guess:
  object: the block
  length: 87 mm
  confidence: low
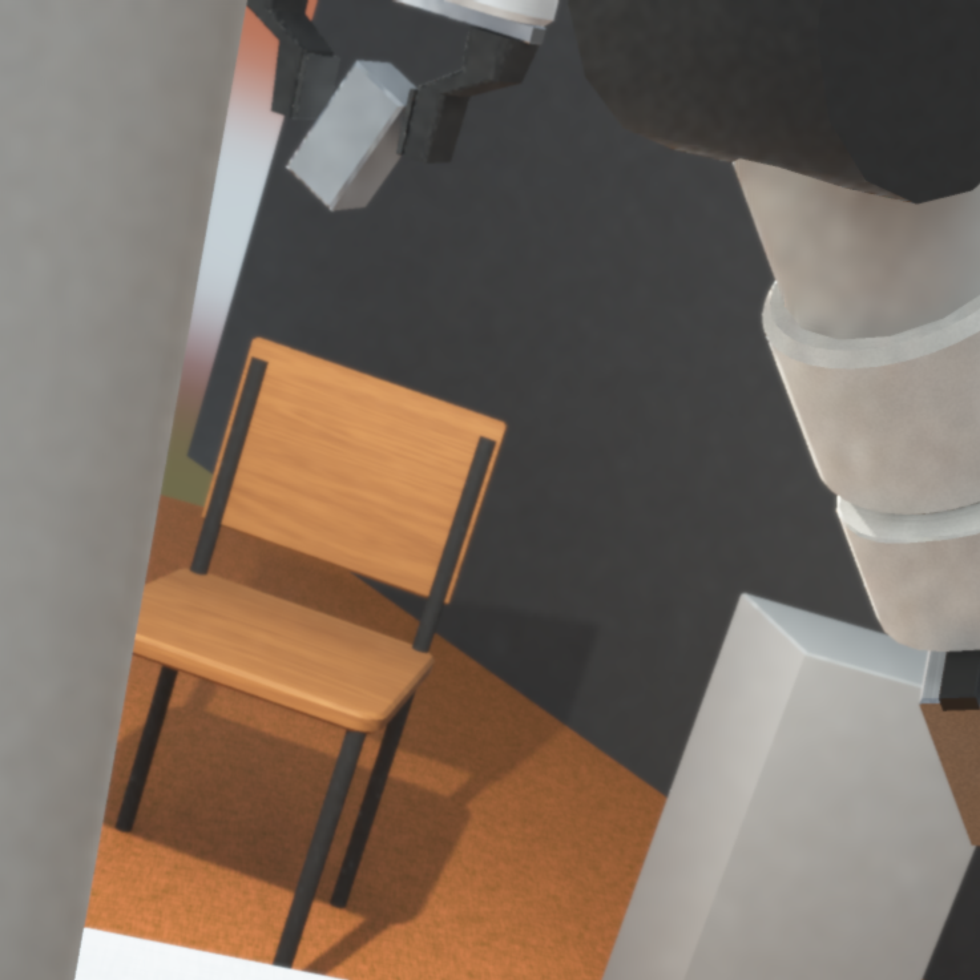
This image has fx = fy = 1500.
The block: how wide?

31 mm

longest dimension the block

54 mm

